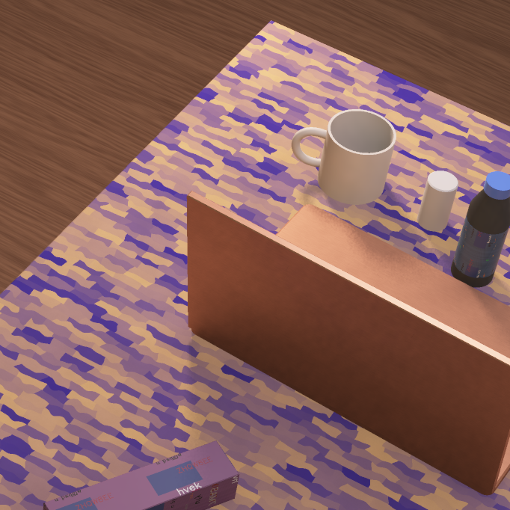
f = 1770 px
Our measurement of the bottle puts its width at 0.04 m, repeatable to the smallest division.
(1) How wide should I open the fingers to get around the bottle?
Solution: 0.04 m
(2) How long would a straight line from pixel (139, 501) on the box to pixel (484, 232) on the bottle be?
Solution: About 0.44 m
